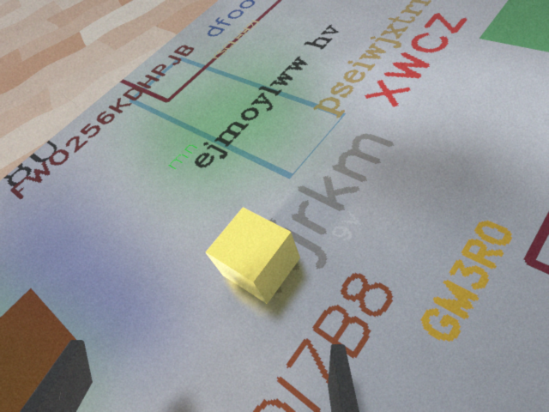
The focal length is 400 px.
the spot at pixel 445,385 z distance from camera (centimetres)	12.8
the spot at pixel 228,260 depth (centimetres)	14.9
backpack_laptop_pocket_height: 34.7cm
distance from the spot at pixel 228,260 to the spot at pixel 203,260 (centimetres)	3.1
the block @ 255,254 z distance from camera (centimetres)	14.8
